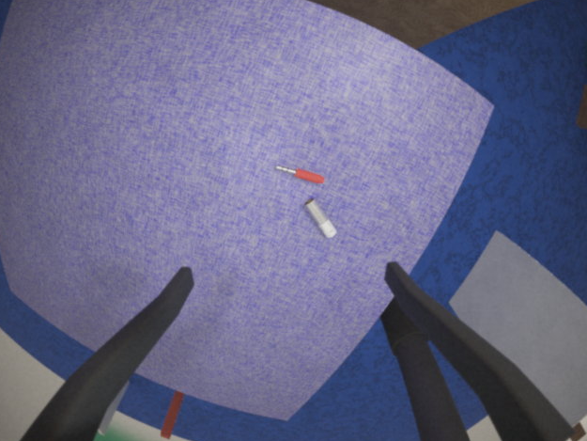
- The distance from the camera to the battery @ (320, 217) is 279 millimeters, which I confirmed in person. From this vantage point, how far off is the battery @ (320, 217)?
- 279 millimeters.
